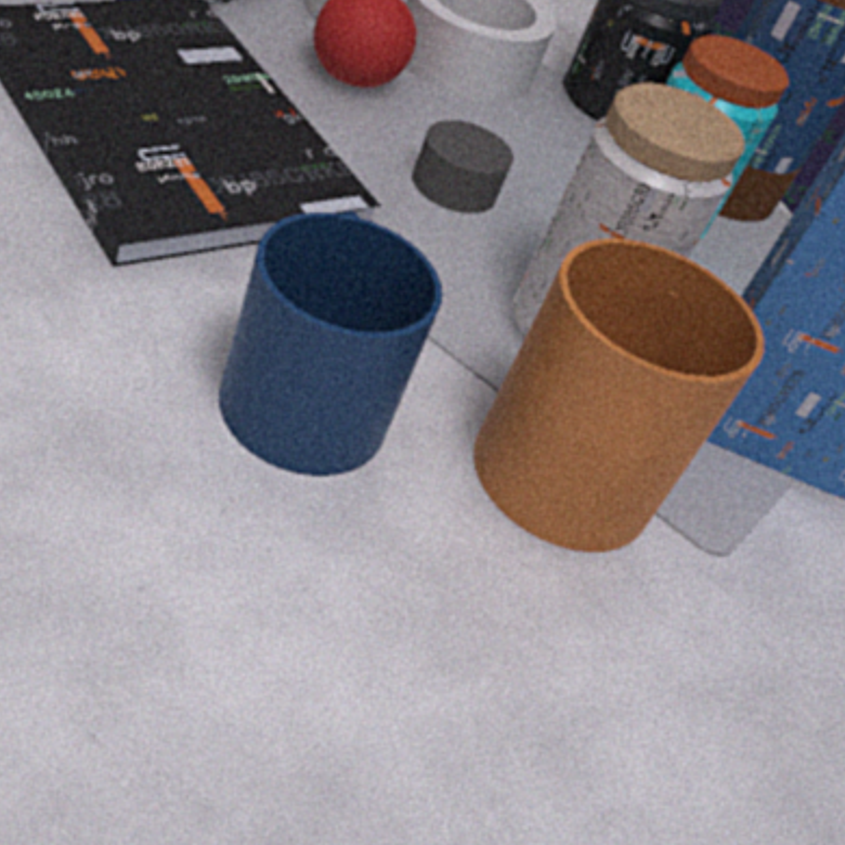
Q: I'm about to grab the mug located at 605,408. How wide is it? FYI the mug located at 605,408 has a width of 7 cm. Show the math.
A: Real span ≈ 7.0 cm, as given
Answer: 7.0 cm
